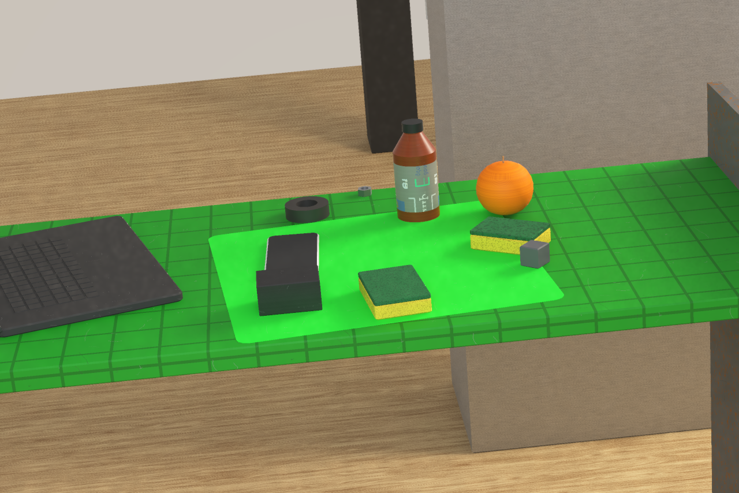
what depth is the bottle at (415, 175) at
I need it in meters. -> Maybe 2.52 meters.
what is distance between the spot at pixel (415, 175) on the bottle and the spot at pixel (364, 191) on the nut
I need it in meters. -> That's roughly 0.16 meters.
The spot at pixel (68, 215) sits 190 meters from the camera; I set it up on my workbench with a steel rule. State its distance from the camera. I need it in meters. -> That 190 meters doesn't fit this picture. I'd estimate 5.56 meters.
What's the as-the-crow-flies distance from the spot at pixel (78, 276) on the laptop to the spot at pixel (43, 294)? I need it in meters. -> About 0.07 meters apart.
